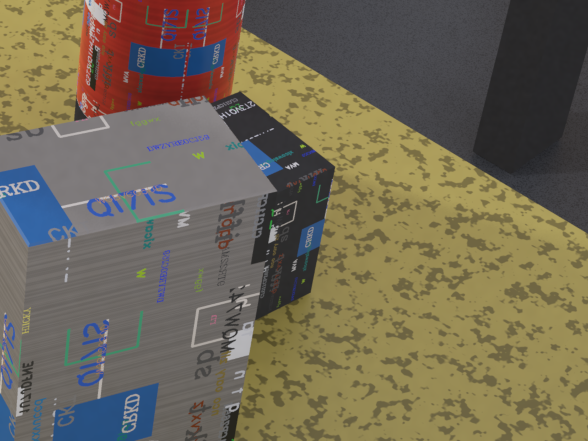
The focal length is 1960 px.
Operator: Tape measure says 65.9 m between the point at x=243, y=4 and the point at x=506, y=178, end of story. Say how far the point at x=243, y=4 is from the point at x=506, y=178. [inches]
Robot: I think there's been a mix-up: it looks like 65.9 inches, not 65.9 m.
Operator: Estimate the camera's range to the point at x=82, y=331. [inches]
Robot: roughly 28 inches
